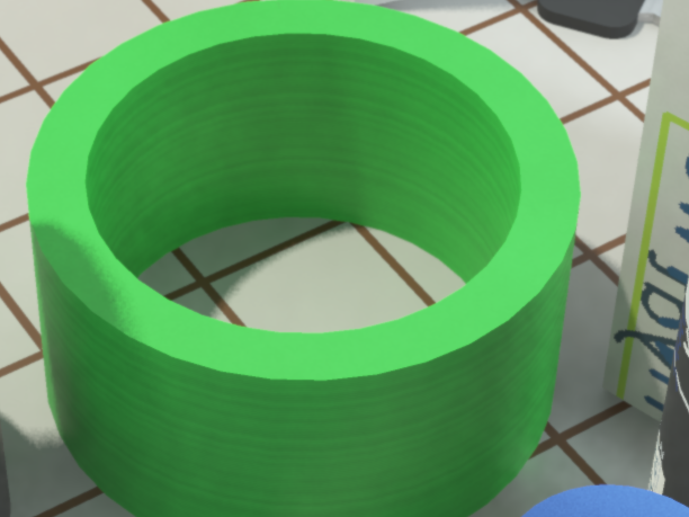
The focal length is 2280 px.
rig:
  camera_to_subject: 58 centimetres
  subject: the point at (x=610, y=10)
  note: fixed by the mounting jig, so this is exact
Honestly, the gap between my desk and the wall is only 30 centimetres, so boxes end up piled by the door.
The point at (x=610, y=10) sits 58 centimetres from the camera.
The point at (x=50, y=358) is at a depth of 46.8 centimetres.
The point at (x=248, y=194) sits 52.3 centimetres from the camera.
